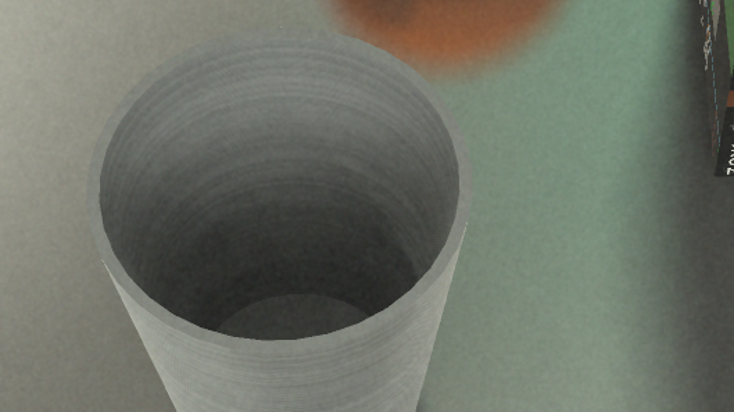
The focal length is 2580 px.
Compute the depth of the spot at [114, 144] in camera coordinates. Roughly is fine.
That's 61 cm.
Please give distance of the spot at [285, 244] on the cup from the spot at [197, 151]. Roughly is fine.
My estimate is 5 cm.
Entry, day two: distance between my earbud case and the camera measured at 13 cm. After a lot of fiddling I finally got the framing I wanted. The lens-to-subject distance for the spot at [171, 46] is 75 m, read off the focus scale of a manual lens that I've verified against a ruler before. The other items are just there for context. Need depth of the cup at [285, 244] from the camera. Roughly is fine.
I'd say 68 cm.
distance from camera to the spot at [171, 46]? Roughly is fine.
75 m can't be right. It looks like about 75 cm.
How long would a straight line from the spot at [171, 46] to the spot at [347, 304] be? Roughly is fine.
Straight line: 10 cm.
